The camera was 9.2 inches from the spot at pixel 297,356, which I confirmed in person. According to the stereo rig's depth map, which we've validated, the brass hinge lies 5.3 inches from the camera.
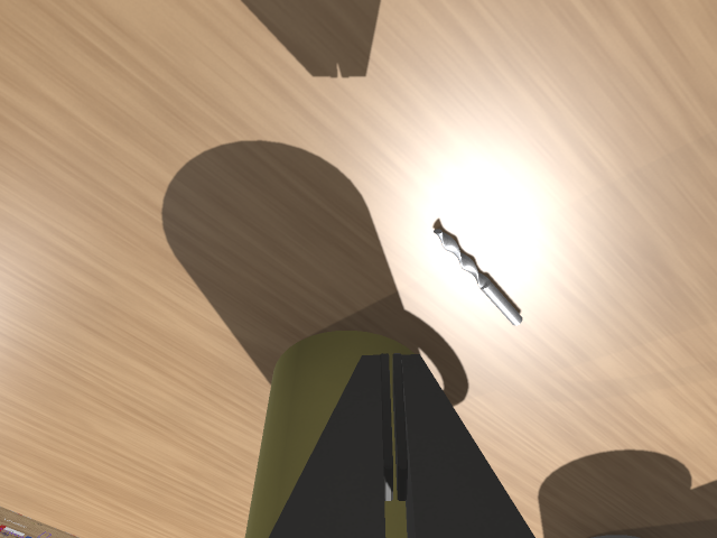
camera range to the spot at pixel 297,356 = 9.2 inches
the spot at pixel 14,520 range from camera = 68.3 inches
